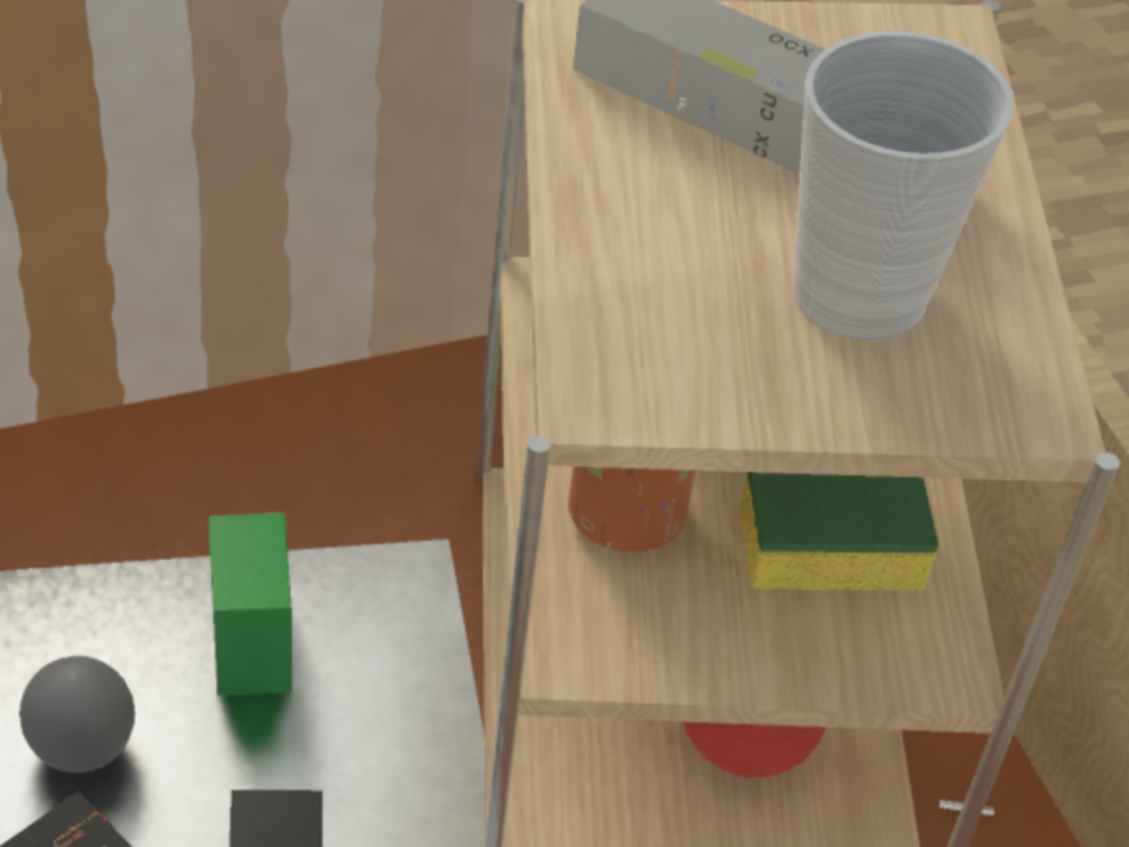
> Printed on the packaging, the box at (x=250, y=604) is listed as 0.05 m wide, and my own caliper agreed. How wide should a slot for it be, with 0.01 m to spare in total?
0.06 m
